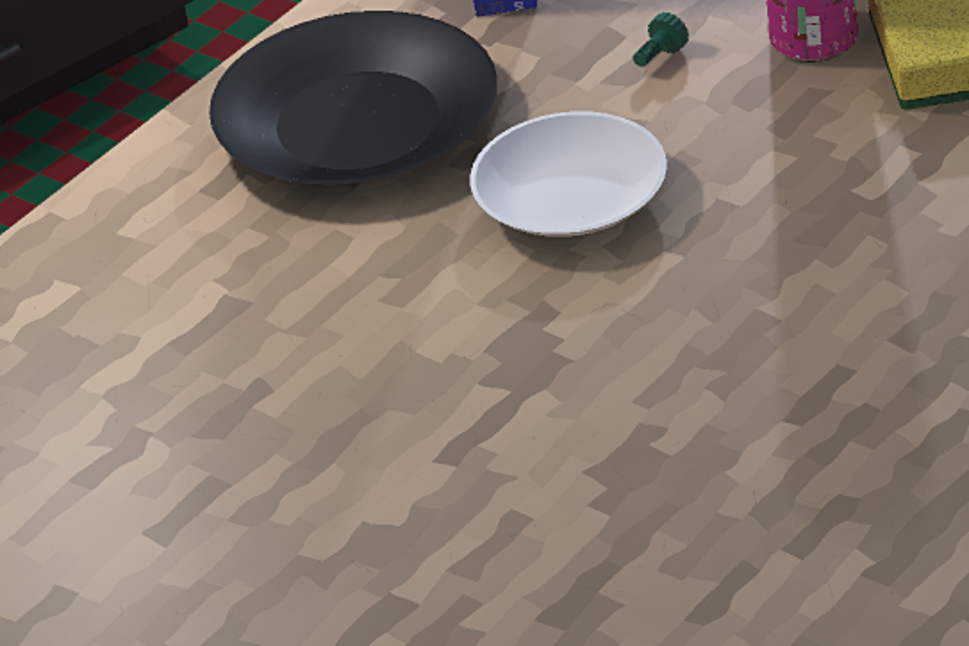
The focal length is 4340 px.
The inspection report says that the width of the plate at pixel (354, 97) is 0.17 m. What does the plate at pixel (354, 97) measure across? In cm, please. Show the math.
Actual size: about 17.0 cm (given)
So the width is 17.0 cm.
